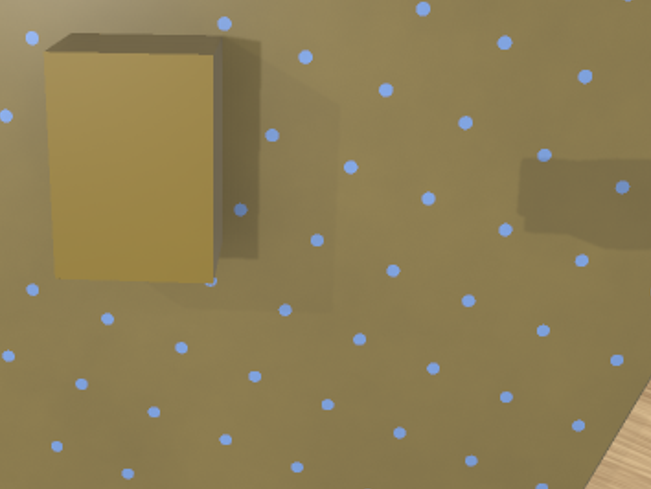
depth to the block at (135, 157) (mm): 360
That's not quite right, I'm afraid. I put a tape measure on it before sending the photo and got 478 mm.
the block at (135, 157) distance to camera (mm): 478
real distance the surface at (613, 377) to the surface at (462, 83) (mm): 199
